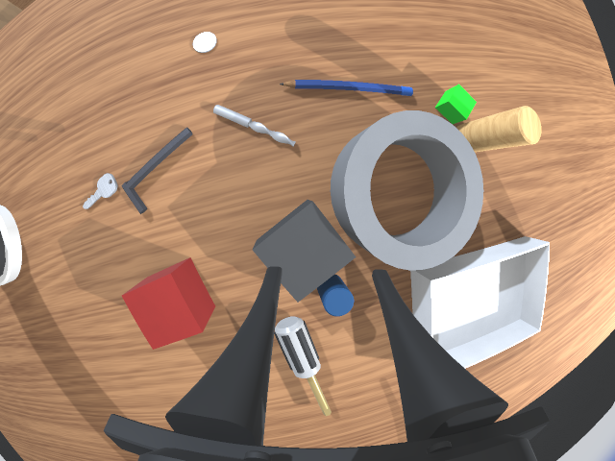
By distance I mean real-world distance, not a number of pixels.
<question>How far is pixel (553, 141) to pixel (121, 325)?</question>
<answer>It comes to 509 millimetres.</answer>
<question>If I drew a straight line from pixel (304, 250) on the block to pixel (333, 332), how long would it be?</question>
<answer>I get 96 millimetres.</answer>
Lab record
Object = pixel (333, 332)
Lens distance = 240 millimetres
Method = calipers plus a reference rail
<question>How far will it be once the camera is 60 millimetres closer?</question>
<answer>Going by the figure you gave, it's 180 millimetres.</answer>
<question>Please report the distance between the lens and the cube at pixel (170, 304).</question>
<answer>That's 175 millimetres.</answer>
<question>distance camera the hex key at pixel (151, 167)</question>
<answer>It's 199 millimetres away.</answer>
